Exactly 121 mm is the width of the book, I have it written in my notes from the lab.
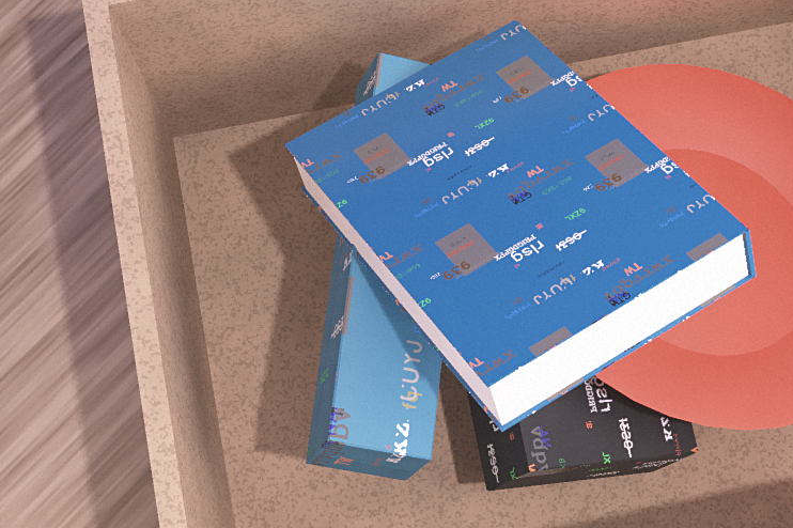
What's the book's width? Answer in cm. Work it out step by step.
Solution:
Actual span = 12.1 cm (given)
No estimate is needed, so the answer is 12.1 cm.
